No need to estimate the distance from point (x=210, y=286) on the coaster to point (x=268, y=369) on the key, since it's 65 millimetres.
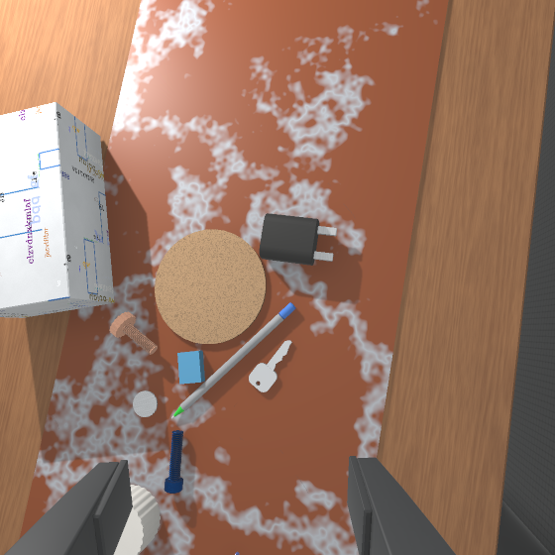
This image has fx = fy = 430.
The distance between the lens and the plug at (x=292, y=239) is 259 millimetres.
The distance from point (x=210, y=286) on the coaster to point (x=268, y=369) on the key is 65 millimetres.
